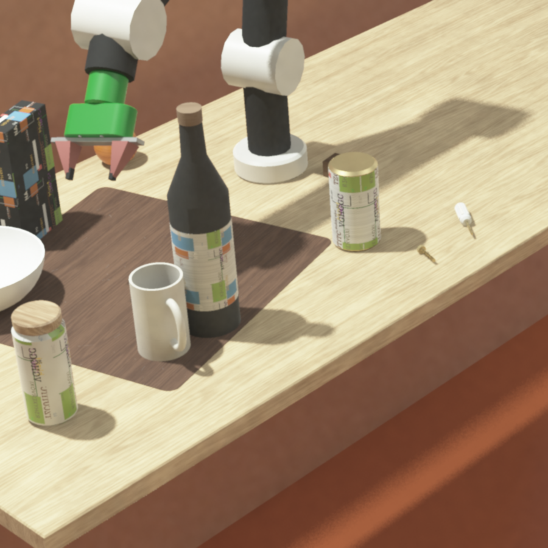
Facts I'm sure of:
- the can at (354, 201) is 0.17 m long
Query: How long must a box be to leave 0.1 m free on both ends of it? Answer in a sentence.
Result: Going by the figure you gave, it's 0.37 m.
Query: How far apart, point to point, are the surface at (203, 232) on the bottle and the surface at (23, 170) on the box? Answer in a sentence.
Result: The vector from the surface at (203, 232) on the bottle to the surface at (23, 170) on the box has a length of 0.47 m.
